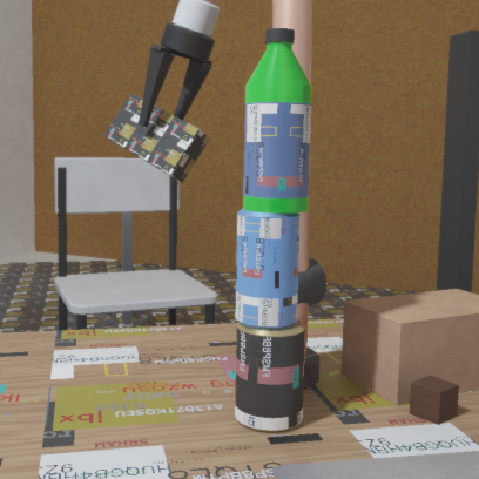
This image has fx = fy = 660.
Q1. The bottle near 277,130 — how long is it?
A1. Roughly 7.4 inches.

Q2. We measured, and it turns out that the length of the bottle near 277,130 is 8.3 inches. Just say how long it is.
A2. 8.3 inches, going by the figure you gave.

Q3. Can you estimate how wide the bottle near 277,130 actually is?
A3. 2.9 inches

